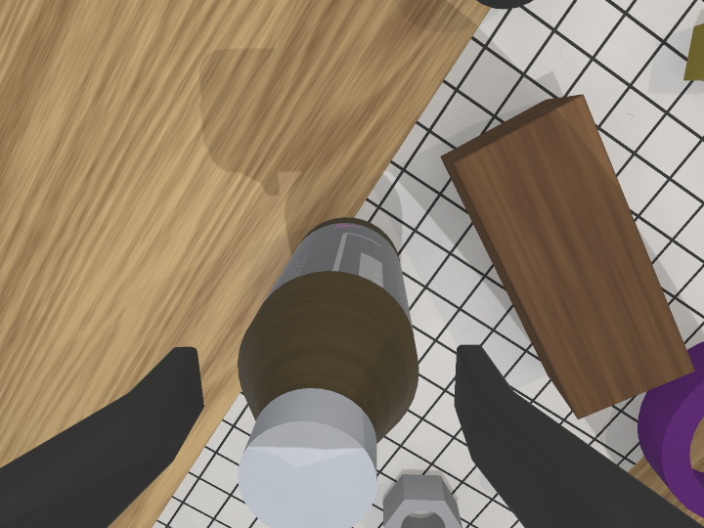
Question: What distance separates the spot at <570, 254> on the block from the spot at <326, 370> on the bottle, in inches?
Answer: 5.2

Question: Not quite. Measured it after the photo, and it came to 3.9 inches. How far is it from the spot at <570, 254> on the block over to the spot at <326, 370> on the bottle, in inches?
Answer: 3.9

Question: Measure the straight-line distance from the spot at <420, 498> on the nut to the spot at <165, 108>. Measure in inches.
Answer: 7.3

